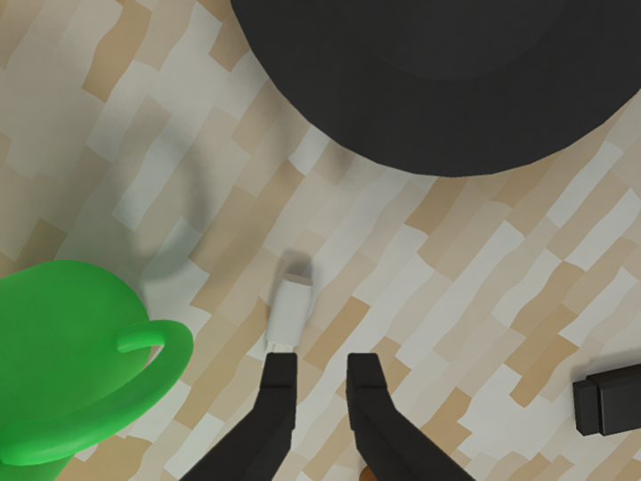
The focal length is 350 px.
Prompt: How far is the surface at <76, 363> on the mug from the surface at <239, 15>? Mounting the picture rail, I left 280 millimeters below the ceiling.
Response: ~131 millimeters.

